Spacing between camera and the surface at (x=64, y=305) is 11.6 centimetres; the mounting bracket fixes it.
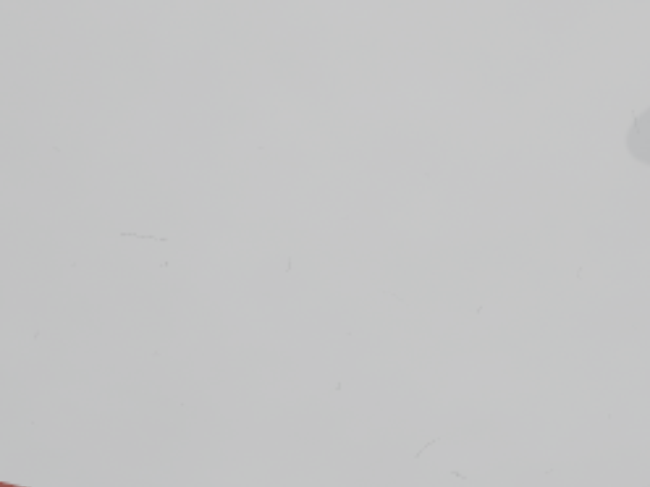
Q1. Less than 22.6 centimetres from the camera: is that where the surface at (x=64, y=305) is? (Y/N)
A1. Y

